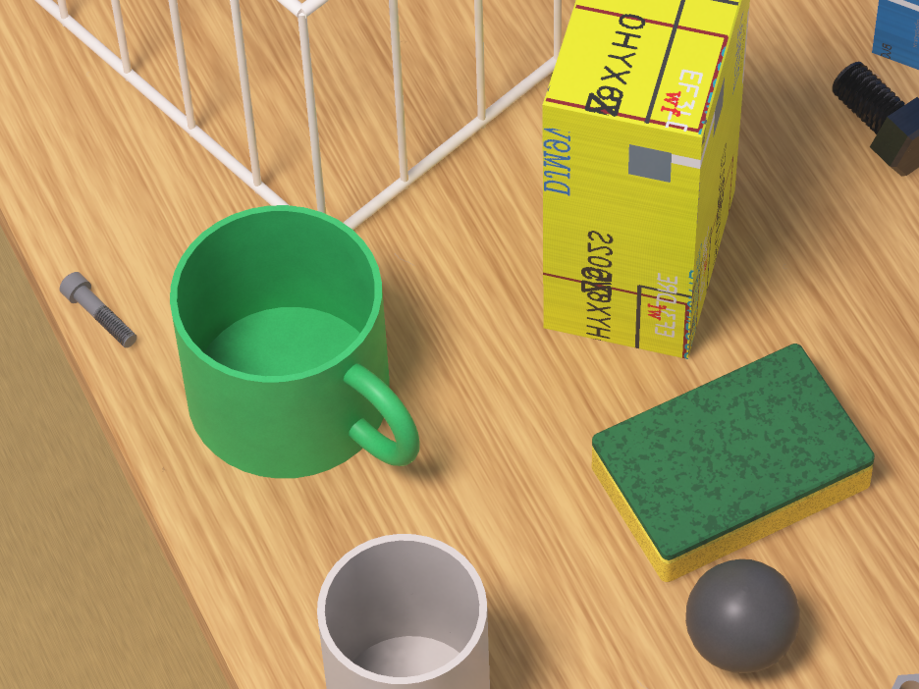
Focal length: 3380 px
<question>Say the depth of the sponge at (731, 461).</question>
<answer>about 1.43m</answer>
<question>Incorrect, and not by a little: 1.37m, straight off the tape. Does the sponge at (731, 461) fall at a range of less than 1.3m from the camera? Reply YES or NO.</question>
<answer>NO</answer>
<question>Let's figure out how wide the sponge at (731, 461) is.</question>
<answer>about 0.07m</answer>
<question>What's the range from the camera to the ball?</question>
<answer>about 1.31m</answer>
